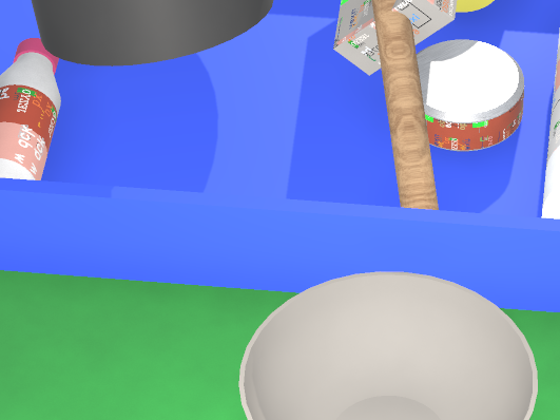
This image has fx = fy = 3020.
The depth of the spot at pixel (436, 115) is 2.06 m.
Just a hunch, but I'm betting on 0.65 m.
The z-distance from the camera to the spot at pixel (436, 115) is 2.06 m.
